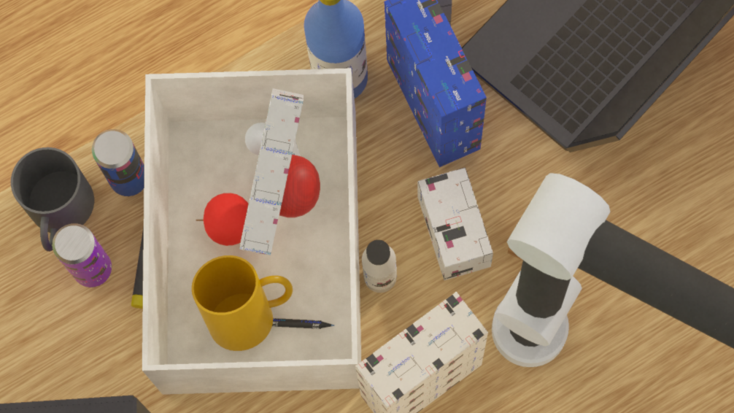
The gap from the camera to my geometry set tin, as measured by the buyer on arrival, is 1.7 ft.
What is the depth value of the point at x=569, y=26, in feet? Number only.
7.6
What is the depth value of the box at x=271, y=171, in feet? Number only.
6.8
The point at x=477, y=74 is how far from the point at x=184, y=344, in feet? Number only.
1.8
